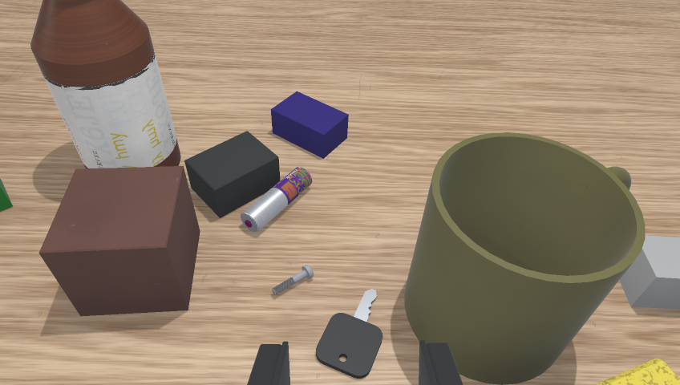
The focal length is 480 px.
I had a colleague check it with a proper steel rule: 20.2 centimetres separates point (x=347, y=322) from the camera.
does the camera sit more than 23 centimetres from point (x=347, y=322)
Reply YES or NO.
NO

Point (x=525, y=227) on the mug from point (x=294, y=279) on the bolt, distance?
10.6 centimetres

